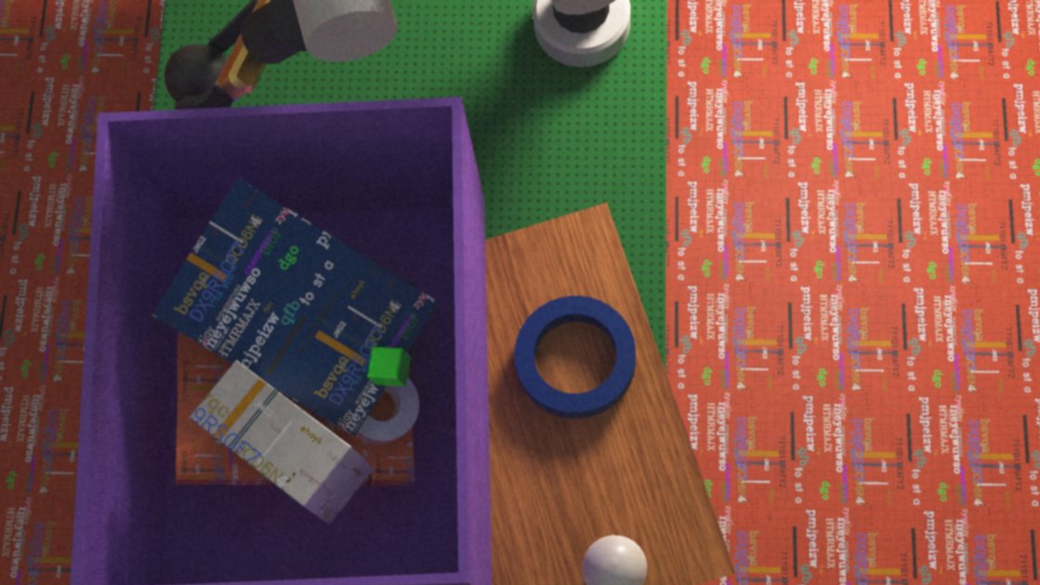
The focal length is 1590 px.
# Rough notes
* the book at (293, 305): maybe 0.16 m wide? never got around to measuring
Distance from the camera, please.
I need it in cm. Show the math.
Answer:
True size ≈ 16.8 cm
Opposite edges: (195, 246), (370, 355)
Size in pixels = √((370 − 195)² + (355 − 246)²) = 206 px
Distance from the camera = focal length × true size ÷ size in pixels = 1590 × 16.8 ÷ 206 = 129.7 cm
